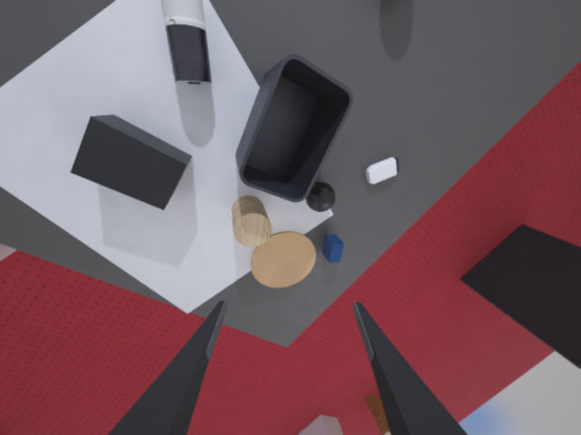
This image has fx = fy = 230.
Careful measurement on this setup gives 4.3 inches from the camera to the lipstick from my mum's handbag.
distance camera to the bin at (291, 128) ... 10.6 inches
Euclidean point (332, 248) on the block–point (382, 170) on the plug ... 5.1 inches
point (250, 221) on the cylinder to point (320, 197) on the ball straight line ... 3.6 inches
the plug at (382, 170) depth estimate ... 12.5 inches
